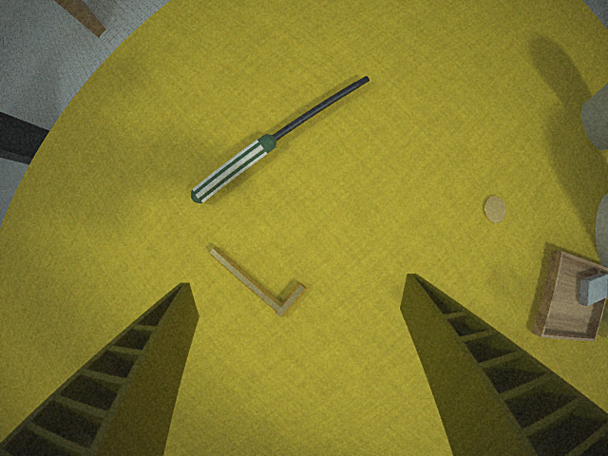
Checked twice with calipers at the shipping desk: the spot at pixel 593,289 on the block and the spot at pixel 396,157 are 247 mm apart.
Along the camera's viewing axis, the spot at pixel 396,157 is 206 mm out.
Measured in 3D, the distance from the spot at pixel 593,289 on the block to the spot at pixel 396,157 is 247 mm.
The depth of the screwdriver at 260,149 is 201 mm.
